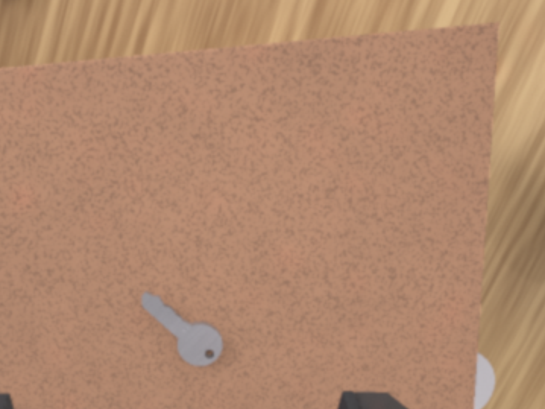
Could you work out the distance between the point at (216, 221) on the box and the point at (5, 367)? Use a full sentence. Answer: Measured in 3D, the distance from the point at (216, 221) on the box to the point at (5, 367) is 10.7 cm.
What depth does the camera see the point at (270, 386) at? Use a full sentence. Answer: The distance from the camera to the point at (270, 386) is 20 cm.
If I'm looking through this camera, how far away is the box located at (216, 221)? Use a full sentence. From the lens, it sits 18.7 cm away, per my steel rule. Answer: The depth of the box located at (216, 221) is 18.7 cm.
